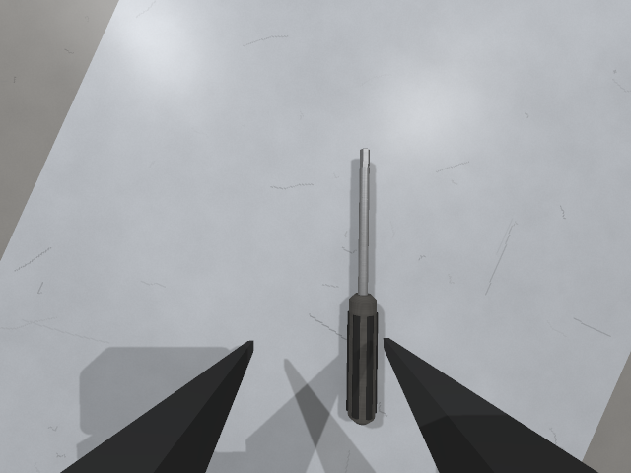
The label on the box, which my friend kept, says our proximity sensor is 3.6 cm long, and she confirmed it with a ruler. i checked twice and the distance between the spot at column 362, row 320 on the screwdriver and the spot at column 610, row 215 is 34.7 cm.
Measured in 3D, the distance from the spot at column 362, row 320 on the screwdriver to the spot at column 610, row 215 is 34.7 cm.
